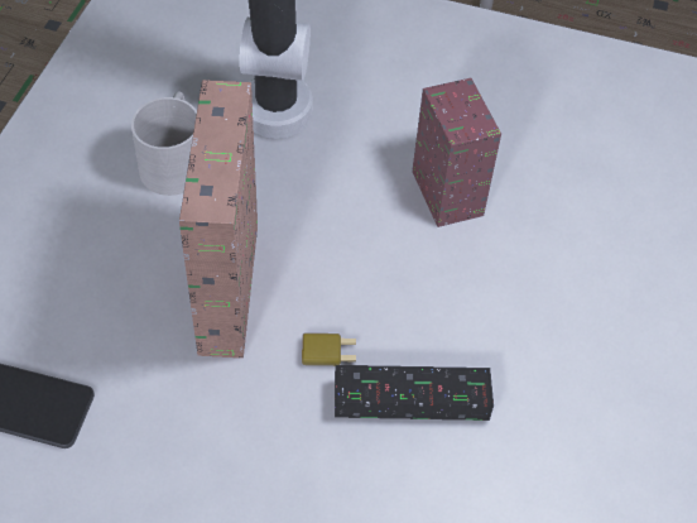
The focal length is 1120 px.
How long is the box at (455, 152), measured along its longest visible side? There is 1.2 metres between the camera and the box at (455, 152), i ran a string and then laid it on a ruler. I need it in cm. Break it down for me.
Depth ≈ 120.0 cm (given)
Opposite edges: (447, 224), (465, 78)
Size in pixels = sqrt((465 - 447)^2 + (224 - 78)^2) = 147 px
Actual size = depth * size in pixels / focal length = 120.0 * 147 / 1120 = 15.8 cm
